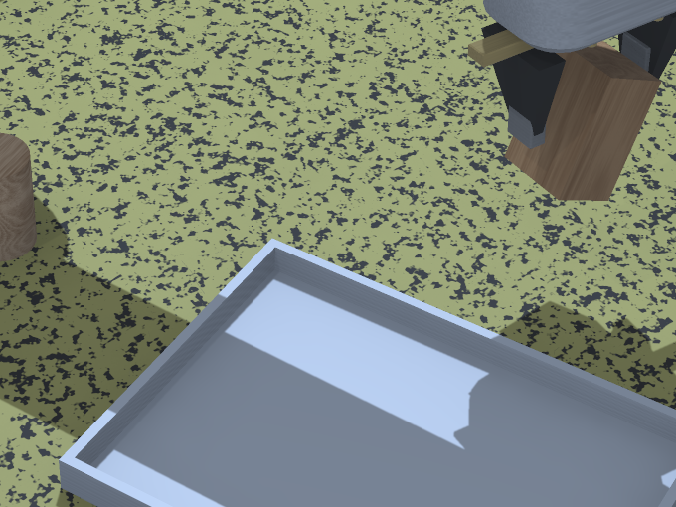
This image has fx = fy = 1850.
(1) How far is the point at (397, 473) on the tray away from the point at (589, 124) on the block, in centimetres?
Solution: ~16.5 cm
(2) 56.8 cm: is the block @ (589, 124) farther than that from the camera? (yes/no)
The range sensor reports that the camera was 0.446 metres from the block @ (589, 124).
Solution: no
